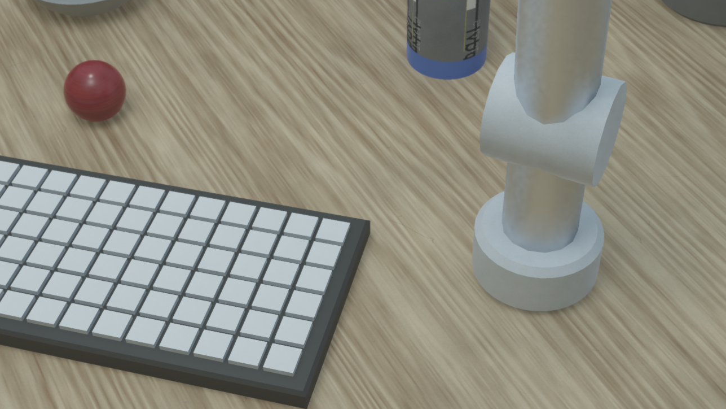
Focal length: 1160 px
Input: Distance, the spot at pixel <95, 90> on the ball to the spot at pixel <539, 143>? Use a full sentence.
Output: The vector from the spot at pixel <95, 90> on the ball to the spot at pixel <539, 143> has a length of 30.9 centimeters.
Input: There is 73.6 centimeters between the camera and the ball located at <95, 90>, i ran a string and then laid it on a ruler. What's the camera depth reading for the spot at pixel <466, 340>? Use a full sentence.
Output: In camera coordinates, the spot at pixel <466, 340> has a depth of 62.8 centimeters.
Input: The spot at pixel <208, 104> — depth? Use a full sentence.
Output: Relative to the camera, the spot at pixel <208, 104> sits at a depth of 77.5 centimeters.
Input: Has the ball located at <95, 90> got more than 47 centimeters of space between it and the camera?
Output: Yes.
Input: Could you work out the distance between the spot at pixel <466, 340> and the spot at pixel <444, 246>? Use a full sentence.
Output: The 3D distance between the spot at pixel <466, 340> and the spot at pixel <444, 246> comes to 7.1 centimeters.
